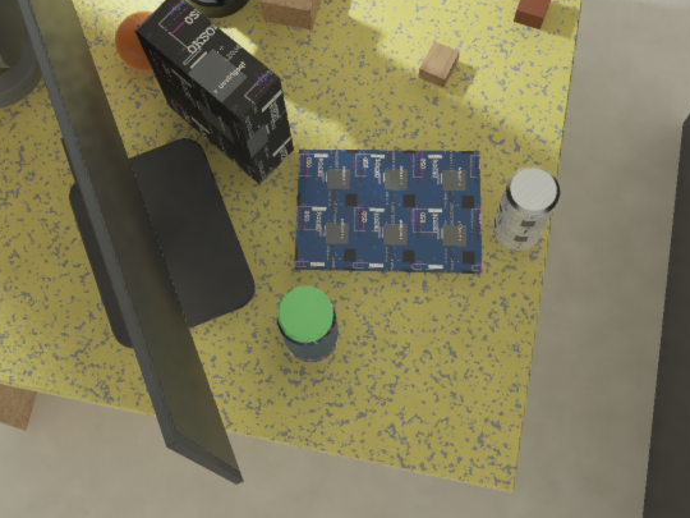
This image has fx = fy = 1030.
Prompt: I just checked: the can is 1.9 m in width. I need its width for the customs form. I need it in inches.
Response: That 1.9 m doesn't fit this picture. I'd estimate 1.9 inches.

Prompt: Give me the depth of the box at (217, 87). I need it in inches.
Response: About 40.7 inches

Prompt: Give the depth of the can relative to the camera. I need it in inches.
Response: About 40.2 inches

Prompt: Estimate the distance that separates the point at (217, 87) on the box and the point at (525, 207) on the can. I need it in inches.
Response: About 13 inches

